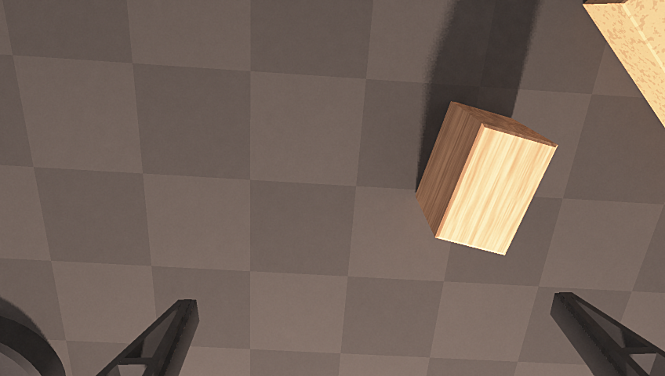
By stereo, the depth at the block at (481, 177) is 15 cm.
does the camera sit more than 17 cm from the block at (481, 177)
No
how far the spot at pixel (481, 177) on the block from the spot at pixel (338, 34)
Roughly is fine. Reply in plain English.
I get 8 cm.
